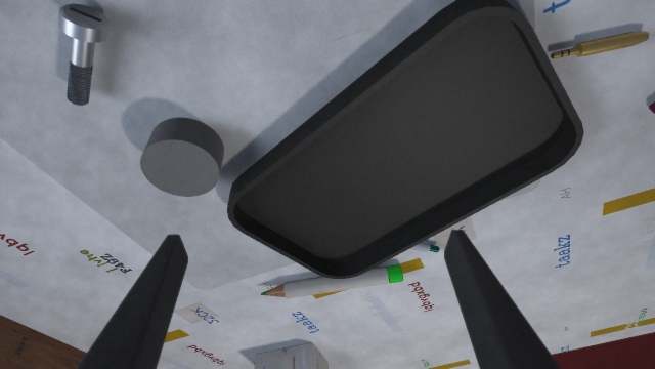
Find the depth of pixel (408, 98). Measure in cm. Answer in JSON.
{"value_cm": 22.1}
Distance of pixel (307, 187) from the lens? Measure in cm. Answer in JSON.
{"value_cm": 26.5}
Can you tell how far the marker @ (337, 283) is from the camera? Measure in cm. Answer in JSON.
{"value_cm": 33.6}
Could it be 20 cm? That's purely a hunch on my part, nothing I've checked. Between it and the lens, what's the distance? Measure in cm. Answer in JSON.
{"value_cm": 33.6}
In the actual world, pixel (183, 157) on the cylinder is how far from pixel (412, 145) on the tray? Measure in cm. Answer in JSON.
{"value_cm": 13.9}
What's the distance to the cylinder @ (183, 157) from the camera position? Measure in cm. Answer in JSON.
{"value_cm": 21.7}
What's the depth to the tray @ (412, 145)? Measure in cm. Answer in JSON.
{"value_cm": 24.5}
